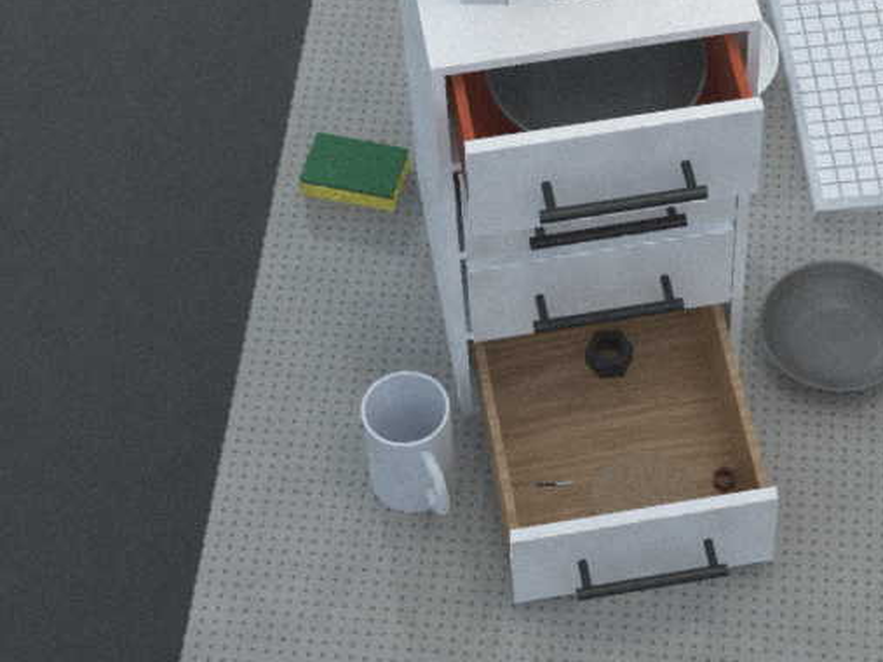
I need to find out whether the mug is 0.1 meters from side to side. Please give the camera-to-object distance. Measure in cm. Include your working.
True span: about 7.3 cm
Edge pixels: (366, 448), (451, 440)
Apparent span = sqrt((451 - 366)^2 + (448 - 440)^2) = 85 px
Focal length: about 2590 px
Depth = focal length * true span / apparent span = 2590 * 7.3 / 85 = 222.4 cm
